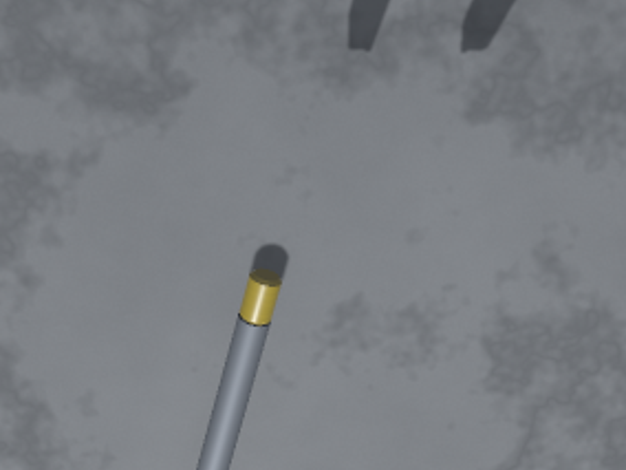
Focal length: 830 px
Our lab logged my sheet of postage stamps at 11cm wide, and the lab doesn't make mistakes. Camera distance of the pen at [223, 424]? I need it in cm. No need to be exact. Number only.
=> 23
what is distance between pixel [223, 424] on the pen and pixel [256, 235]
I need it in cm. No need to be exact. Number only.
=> 5
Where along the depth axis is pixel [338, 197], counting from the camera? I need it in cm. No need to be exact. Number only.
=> 21
